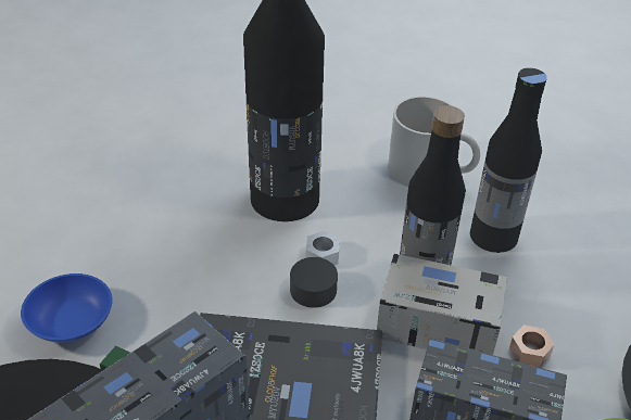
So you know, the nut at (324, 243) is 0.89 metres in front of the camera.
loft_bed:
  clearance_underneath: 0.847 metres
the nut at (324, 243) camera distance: 0.89 metres.
